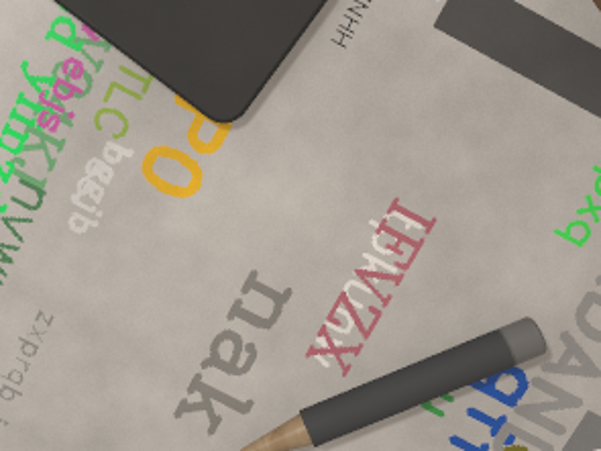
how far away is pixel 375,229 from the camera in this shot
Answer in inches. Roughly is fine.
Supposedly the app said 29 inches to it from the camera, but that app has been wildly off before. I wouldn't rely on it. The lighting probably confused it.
14 inches
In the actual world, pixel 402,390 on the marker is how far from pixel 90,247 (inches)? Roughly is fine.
6 inches
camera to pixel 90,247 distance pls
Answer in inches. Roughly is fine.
14 inches
